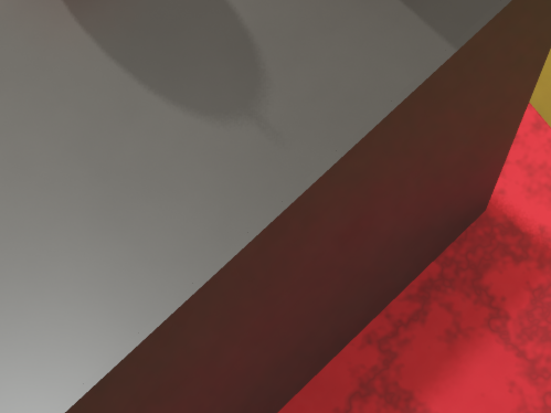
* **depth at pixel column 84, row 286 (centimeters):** 74.4
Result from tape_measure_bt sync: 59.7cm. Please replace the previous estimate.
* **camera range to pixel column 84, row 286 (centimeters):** 59.7
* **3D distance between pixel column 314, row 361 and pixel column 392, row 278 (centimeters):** 6
